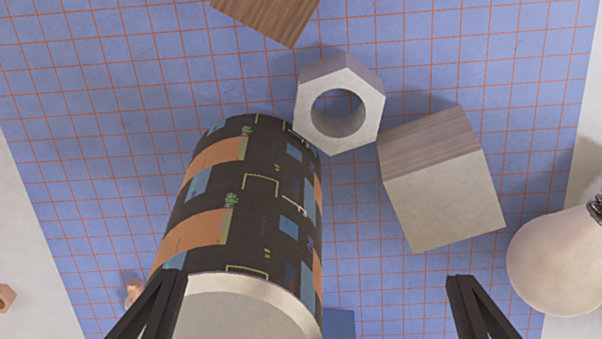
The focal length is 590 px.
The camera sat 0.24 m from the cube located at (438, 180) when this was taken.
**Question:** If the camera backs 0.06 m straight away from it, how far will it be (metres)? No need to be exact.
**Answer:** It works out to 0.3 m.

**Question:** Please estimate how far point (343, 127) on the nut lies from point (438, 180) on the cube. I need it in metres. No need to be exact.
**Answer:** It comes to 0.05 m.

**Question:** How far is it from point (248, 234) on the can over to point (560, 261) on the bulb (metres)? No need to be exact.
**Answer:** I get 0.15 m.

